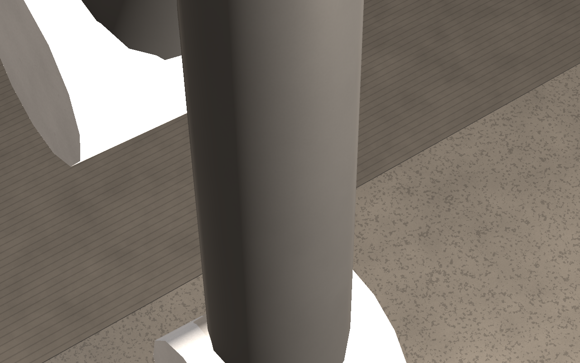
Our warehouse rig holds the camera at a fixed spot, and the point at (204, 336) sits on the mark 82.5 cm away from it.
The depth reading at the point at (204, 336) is 82.5 cm.
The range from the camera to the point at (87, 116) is 66.8 cm.
